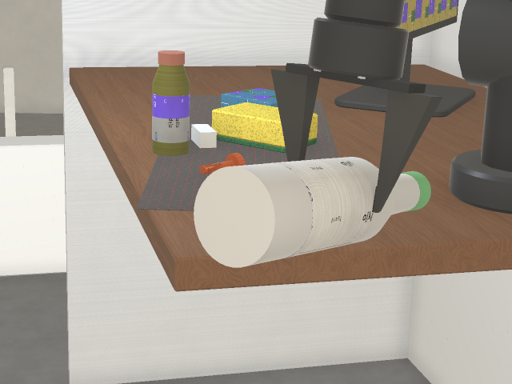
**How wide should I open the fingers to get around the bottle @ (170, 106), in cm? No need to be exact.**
4

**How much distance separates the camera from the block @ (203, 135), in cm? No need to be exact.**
120

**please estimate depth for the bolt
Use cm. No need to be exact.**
107

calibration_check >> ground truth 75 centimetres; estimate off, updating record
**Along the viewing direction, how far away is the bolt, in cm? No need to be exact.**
75

